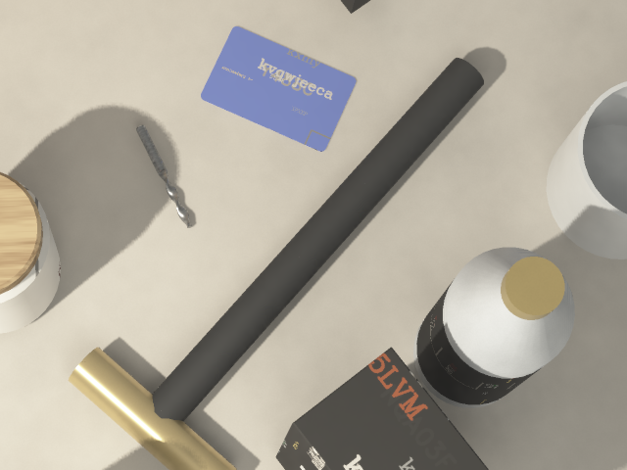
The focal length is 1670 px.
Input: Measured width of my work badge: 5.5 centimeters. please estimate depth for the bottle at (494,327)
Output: About 86.1 centimeters
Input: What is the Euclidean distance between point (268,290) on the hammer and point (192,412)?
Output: About 8.7 centimeters
